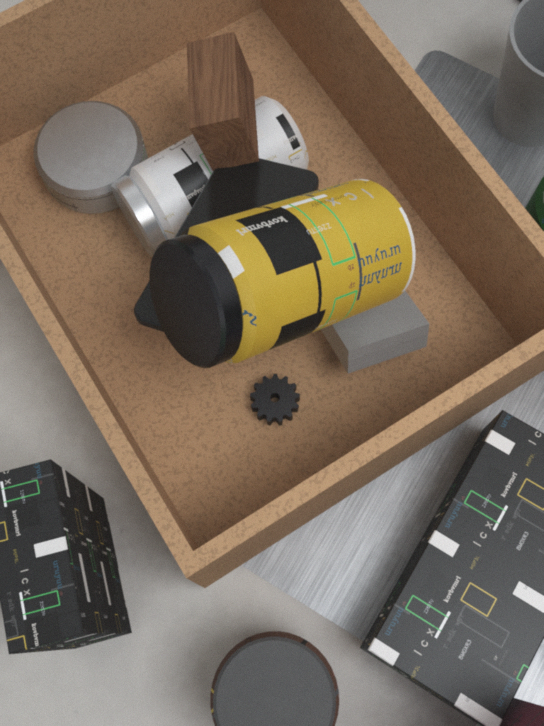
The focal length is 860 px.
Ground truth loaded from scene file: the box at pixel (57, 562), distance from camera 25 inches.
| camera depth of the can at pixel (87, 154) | 35.9 inches |
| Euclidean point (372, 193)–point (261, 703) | 16.6 inches |
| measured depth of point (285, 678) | 26.7 inches |
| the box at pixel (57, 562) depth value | 25 inches |
